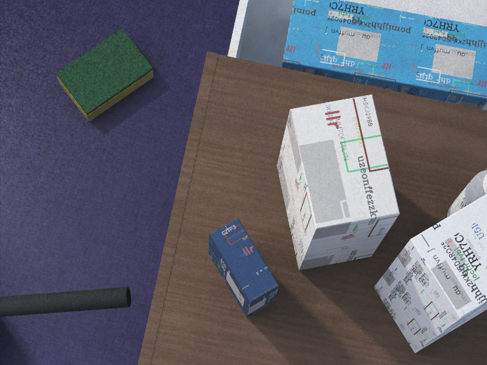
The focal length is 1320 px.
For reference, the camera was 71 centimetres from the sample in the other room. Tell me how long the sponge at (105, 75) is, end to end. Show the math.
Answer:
Distance: about 156.9 cm
Opposite edges: (71, 98), (139, 50)
Span in pixels = sqrt((139 - 71)^2 + (98 - 50)^2) = 83 px
Actual span = distance * span in pixels / focal length = 156.9 * 83 / 1320 = 9.9 cm
